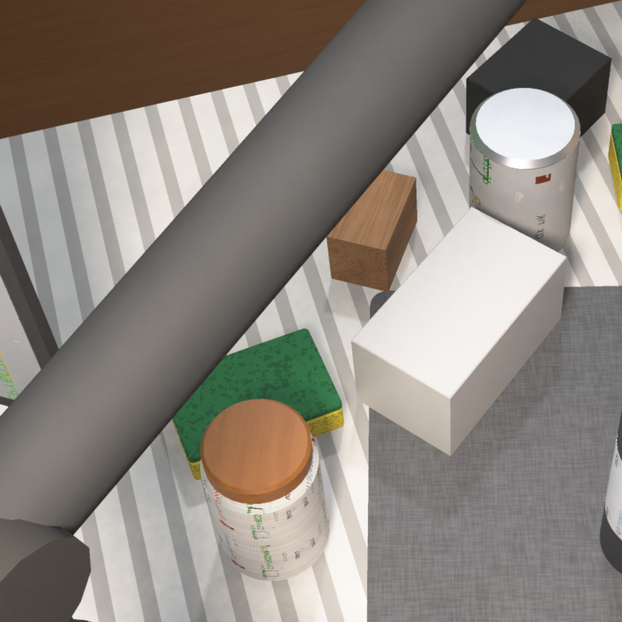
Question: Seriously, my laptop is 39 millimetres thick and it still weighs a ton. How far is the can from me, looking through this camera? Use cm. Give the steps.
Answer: Actual size: about 7.1 cm
Opposite edges: (470, 162), (575, 173)
Size in the image = sqrt((575 - 470)^2 + (173 - 162)^2) = 106 px
Focal length: about 1400 px
Distance from the camera = focal length * actual size / size in the image = 1400 * 7.1 / 106 = 93.8 cm
